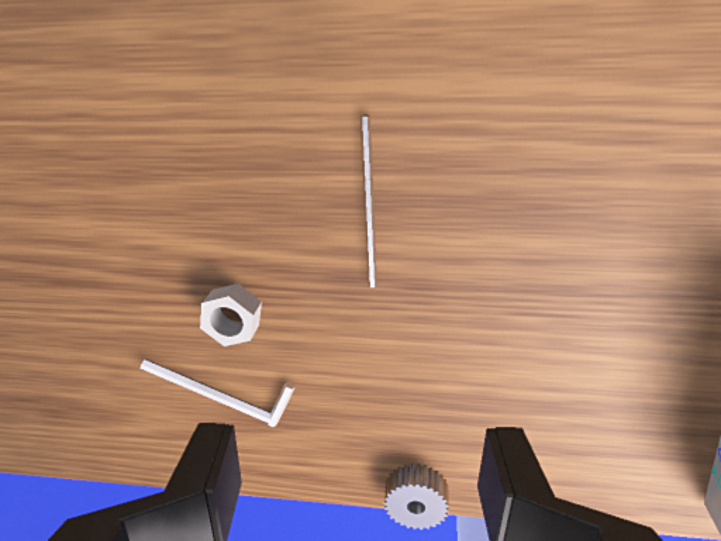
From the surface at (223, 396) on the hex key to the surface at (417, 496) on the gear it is 120 mm.
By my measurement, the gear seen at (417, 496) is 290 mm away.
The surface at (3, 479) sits 1846 mm from the camera.
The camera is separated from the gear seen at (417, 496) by 290 mm.
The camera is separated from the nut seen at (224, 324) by 267 mm.
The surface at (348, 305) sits 258 mm from the camera.
